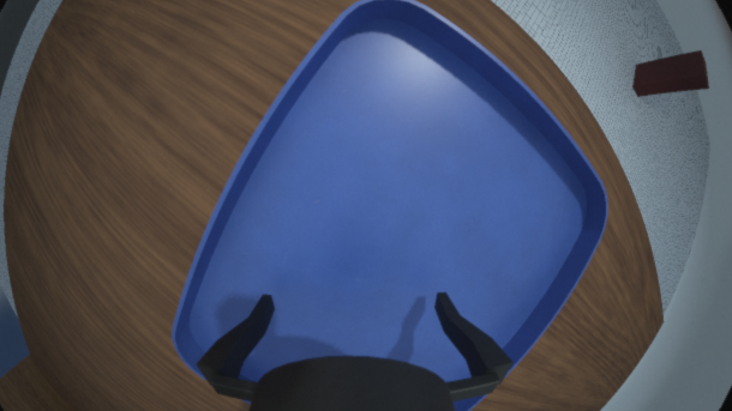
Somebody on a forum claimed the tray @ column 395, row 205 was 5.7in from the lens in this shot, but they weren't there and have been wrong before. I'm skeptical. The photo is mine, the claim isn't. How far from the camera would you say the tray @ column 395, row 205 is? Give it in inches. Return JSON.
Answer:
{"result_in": 6}
